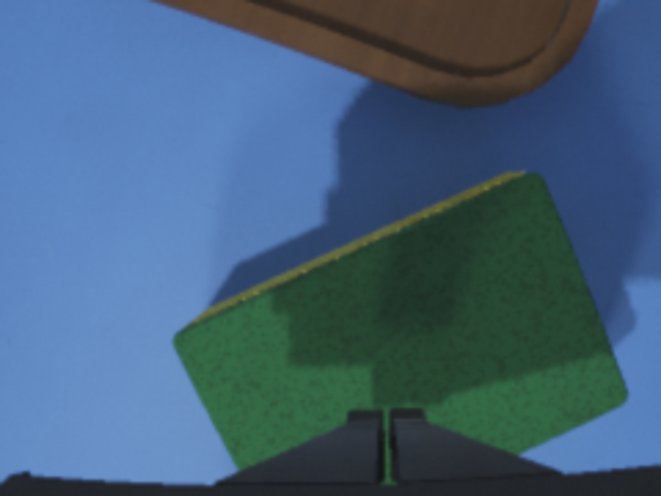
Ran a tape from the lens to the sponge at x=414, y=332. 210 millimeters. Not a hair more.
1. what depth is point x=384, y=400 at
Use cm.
21.3 centimetres
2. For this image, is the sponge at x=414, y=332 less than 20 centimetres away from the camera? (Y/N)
N
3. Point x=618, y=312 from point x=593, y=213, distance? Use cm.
3.9 centimetres
